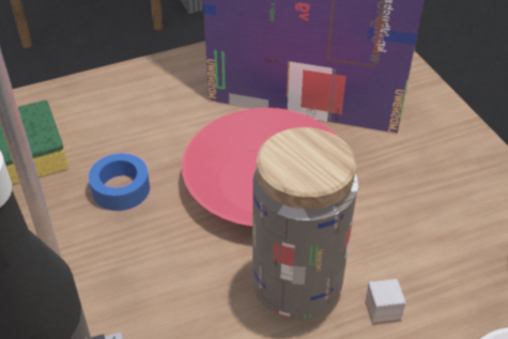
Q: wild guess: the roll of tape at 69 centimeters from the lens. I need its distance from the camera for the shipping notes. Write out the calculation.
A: Physical size ~ 4.9 cm
Edge pixels: (89, 181), (149, 181)
Size in the image = 149 - 89 = 60 px
Focal length ~ 740 px
Distance = focal length * physical size / size in the image = 740 * 4.9 / 60 = 60.4 cm
